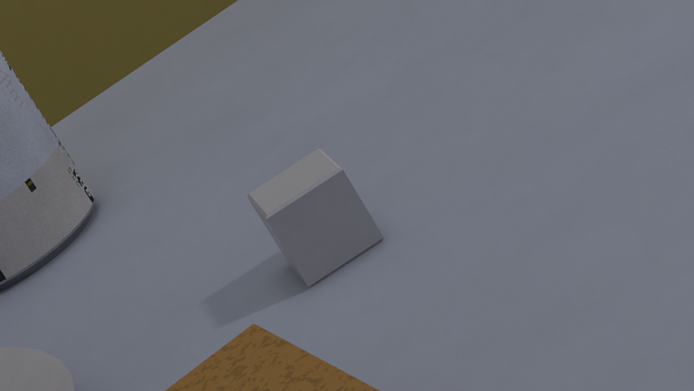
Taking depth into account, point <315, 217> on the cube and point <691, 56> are 13 centimeters apart.
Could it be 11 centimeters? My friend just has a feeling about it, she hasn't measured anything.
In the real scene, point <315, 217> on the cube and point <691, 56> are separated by 13 centimeters, point to point.
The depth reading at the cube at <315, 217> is 63 centimeters.
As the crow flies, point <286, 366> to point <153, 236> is 26 centimeters.
